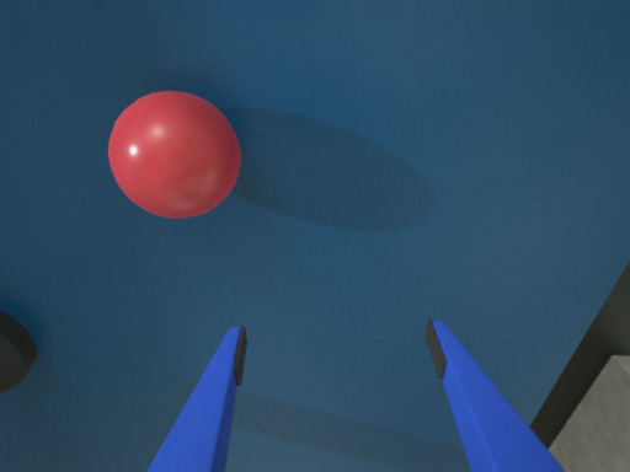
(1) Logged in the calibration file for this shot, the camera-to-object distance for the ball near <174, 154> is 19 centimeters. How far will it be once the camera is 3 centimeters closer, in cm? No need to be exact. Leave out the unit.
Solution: 16
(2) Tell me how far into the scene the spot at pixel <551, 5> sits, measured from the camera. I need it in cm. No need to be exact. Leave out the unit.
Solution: 22
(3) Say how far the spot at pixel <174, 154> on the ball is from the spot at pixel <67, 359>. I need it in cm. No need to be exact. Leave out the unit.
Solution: 26
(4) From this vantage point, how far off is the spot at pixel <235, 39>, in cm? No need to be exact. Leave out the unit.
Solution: 22
